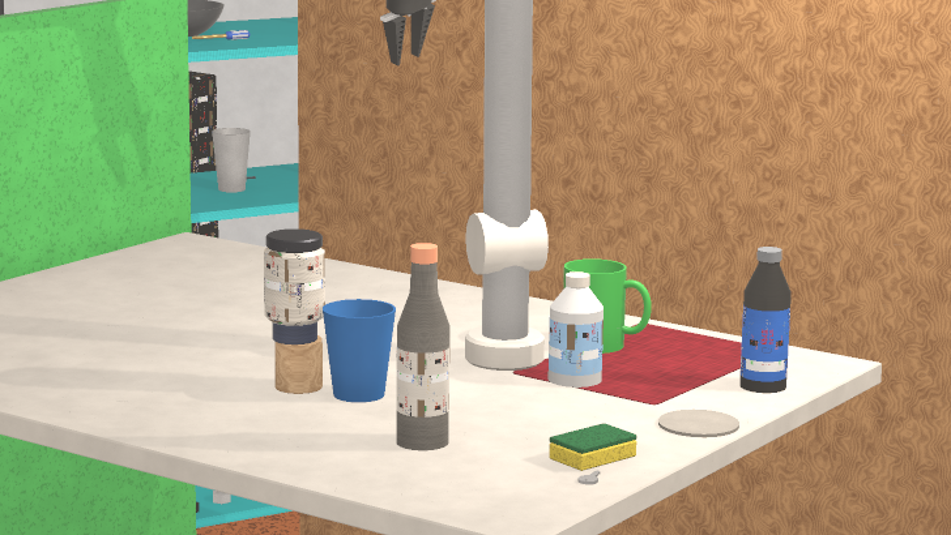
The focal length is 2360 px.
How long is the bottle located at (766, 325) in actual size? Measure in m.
Around 0.18 meters, longest side.
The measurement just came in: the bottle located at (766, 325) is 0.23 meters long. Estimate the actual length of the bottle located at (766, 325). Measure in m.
It's 0.23 meters long.
